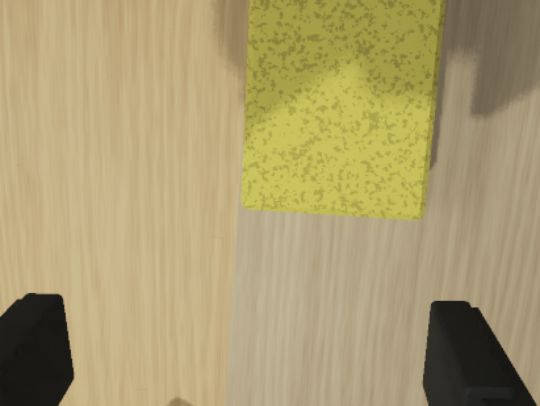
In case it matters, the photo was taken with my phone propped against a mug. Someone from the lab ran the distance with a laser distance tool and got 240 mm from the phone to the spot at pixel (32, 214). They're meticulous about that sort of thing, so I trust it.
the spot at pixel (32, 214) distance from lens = 240 mm
